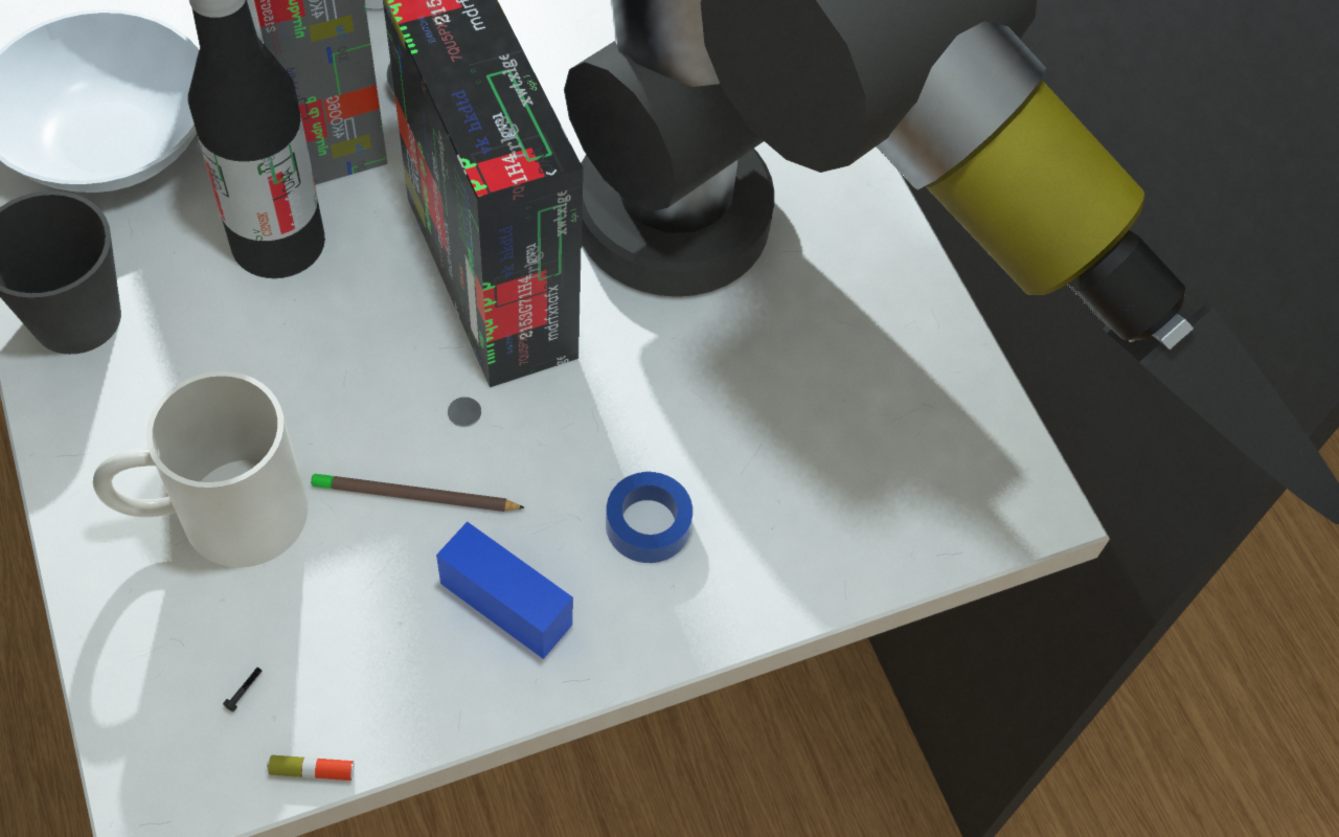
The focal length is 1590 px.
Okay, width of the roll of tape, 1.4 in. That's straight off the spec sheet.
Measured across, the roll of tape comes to 1.4 in.
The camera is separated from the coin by 27.4 in.
